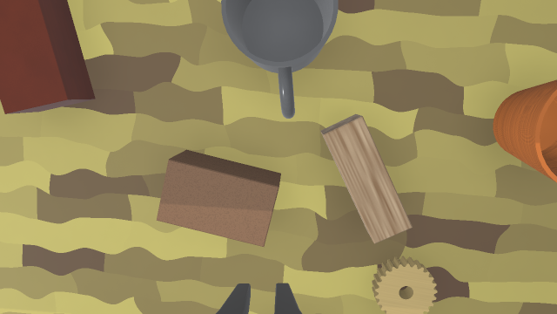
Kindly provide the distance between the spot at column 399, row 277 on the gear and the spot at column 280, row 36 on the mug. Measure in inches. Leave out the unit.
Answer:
9.4
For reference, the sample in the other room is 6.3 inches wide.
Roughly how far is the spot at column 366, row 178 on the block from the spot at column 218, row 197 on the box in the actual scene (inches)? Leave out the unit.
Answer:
4.7
